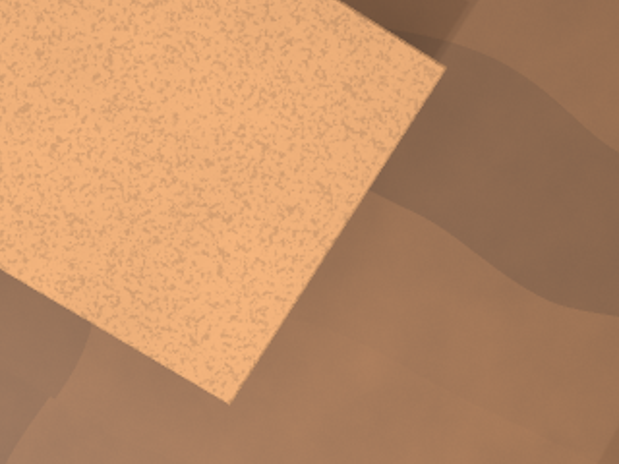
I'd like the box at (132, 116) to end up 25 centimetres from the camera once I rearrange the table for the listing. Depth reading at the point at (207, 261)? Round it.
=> The point at (207, 261) has a depth from the camera of 34 centimetres.
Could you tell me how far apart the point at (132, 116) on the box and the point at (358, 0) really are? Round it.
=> The direct distance between the point at (132, 116) on the box and the point at (358, 0) works out to 9 centimetres.
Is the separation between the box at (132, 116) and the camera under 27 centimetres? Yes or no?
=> No.
